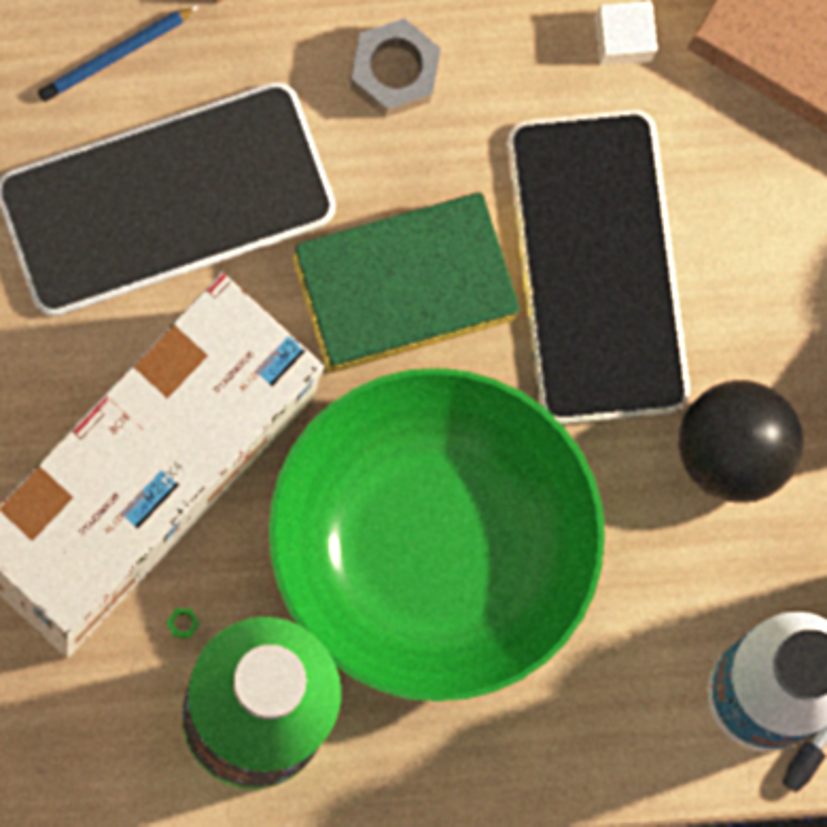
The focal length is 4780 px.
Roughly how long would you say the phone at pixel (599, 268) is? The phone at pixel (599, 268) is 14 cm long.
14 cm
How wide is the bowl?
15 cm
